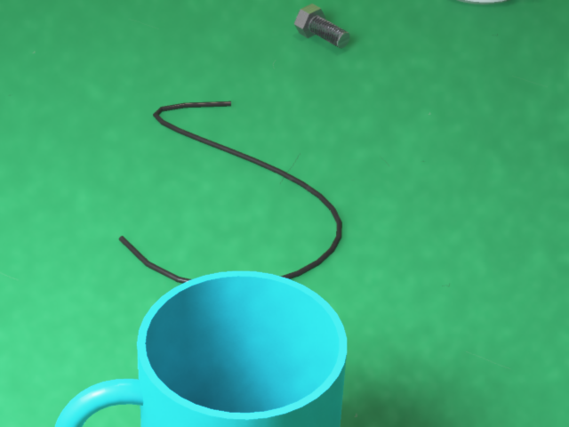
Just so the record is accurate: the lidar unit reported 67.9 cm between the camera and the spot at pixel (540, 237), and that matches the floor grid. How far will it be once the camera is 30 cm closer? 37.9 cm.
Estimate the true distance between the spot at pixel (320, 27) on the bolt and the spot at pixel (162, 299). 34.1 cm.
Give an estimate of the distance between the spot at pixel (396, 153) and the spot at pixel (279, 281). 23.6 cm.
